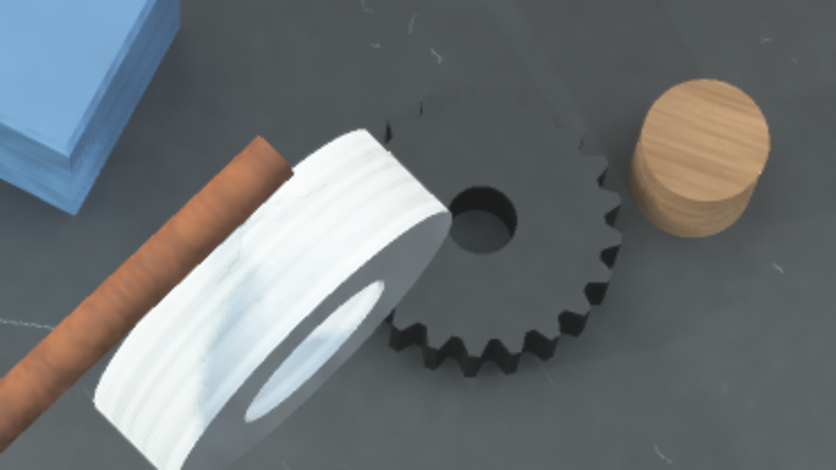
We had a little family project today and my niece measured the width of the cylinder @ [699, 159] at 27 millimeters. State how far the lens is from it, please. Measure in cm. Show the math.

Actual size = 2.7 cm (given)
Edge pixels: (641, 134), (756, 183)
Size in pixels = sqrt((756 - 641)^2 + (183 - 134)^2) = 125 px
Focal length: about 4460 px
Distance from the camera = focal length * actual size / size in pixels = 4460 * 2.7 / 125 = 96.3 cm
